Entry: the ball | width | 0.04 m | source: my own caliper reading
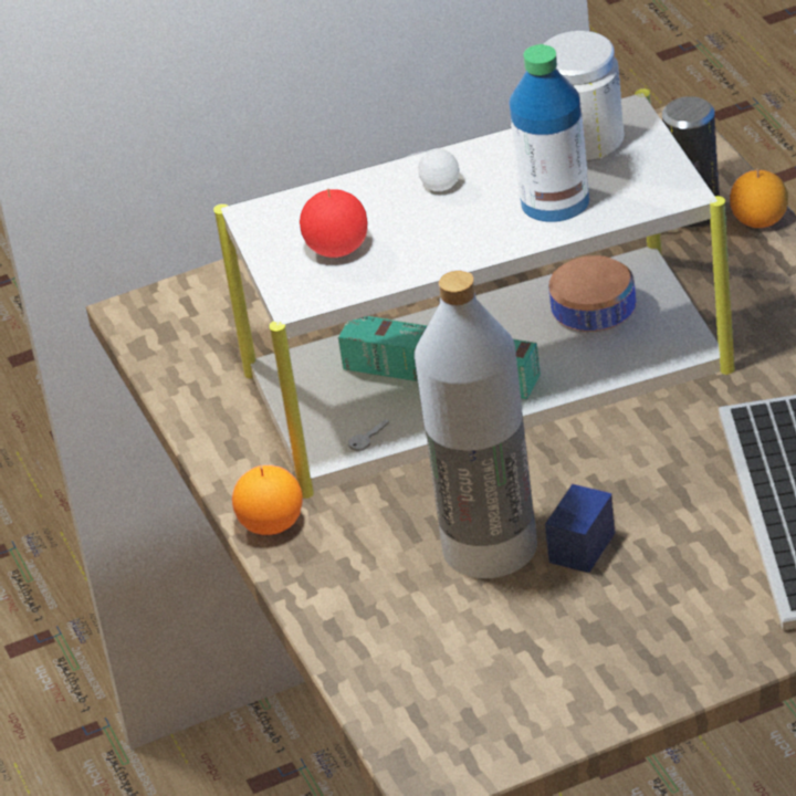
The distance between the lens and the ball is 3.17 m.
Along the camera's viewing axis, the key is 3.22 m out.
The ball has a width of 0.04 m.
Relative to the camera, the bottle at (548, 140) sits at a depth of 3.08 m.
